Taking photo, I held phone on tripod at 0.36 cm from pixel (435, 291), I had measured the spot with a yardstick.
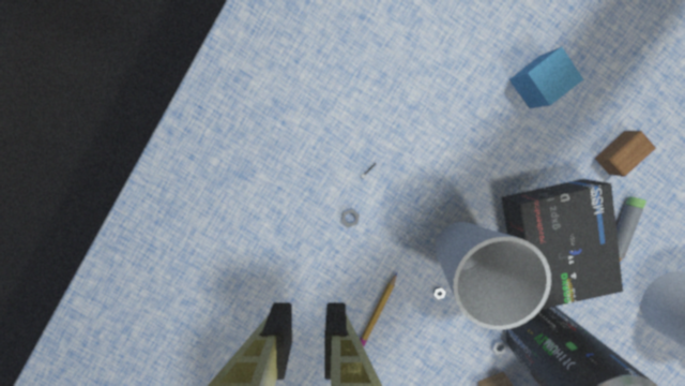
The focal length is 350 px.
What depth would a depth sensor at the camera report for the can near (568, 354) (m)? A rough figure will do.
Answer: 0.29 meters
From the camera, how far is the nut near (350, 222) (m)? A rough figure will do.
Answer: 0.35 meters
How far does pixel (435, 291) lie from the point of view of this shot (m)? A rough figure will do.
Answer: 0.36 cm can't be right. It looks like about 0.36 meters.
